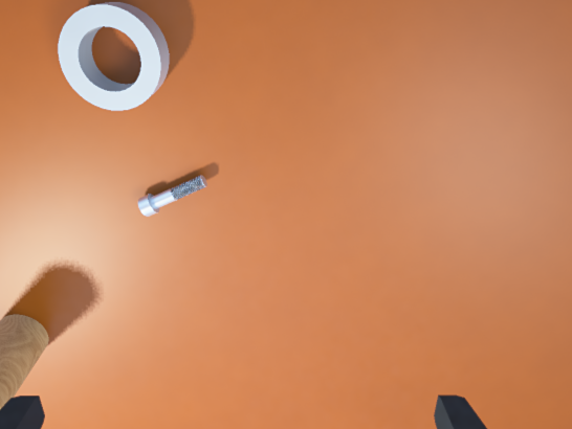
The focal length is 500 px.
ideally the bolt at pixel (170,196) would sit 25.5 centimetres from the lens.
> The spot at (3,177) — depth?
Approximately 30.4 centimetres
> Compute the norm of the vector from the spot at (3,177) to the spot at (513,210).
Approximately 31.3 centimetres
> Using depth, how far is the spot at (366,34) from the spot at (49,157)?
Approximately 19.6 centimetres
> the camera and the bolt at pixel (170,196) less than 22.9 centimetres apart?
Nope
